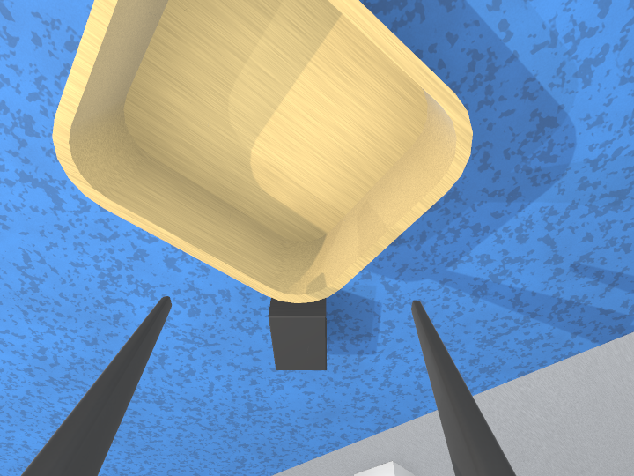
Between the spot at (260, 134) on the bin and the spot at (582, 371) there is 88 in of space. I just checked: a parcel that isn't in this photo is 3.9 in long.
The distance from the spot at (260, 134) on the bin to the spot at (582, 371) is 88 in.
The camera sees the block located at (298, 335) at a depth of 12 in.
